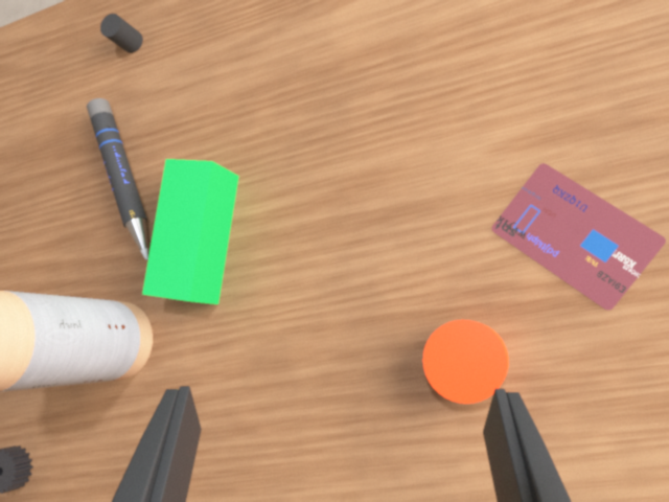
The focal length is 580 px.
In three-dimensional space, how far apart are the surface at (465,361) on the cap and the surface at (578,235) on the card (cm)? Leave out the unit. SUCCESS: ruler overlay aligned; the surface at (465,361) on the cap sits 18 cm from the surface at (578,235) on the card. 18
